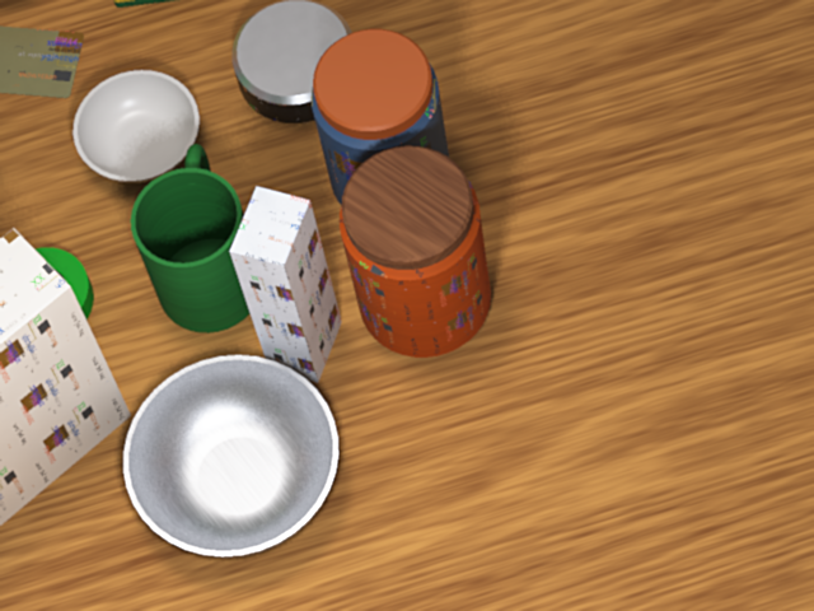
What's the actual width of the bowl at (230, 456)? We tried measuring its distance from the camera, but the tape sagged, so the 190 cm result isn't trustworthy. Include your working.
Distance from the camera ≈ 159.2 cm
Edges: (124, 456), (337, 456)
Size in the image = 337 − 124 = 213 px
Focal length ≈ 2520 px
Physical size = distance from the camera × size in the image ÷ focal length = 159.2 × 213 ÷ 2520 = 13.5 cm
